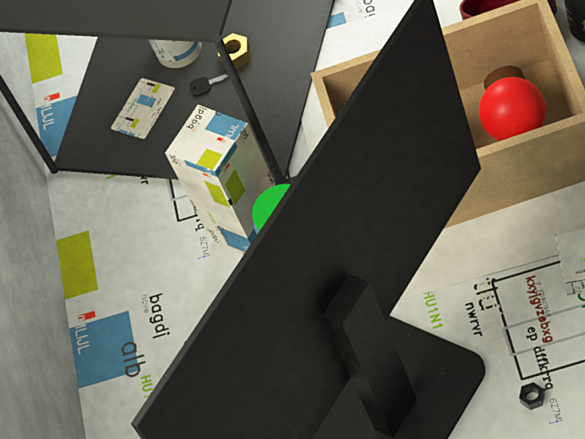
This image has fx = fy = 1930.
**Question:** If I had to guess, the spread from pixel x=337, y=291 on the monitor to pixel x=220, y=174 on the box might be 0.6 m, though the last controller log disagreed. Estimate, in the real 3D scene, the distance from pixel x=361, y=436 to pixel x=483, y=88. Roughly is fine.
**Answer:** roughly 0.5 m

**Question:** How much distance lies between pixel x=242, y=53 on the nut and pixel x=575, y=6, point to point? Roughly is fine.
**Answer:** Roughly 0.4 m in a straight line.

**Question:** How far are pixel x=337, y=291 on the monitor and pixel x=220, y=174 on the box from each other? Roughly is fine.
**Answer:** Just about 0.3 m.

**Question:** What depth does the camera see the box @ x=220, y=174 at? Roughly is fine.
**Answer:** Roughly 2.2 m.

